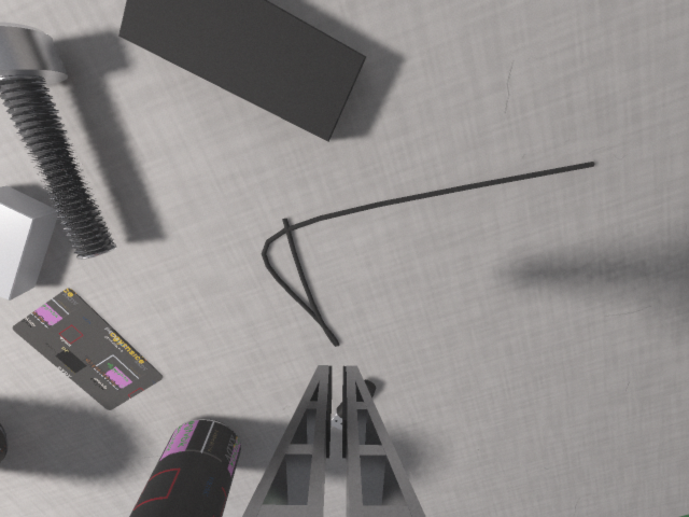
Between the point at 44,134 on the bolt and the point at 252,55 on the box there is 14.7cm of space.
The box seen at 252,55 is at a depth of 21.8cm.
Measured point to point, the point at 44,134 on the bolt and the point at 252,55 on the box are 14.7cm apart.
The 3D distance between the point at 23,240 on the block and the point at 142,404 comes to 19cm.
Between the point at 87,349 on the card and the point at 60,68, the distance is 24cm.
